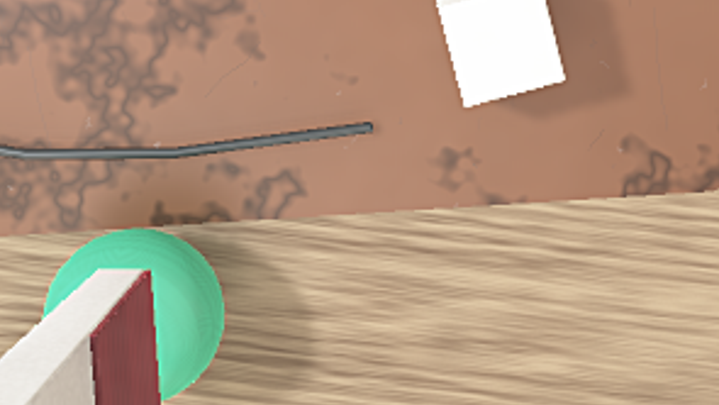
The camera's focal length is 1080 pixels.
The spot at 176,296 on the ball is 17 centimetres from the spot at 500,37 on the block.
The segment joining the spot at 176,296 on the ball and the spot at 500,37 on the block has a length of 17 centimetres.
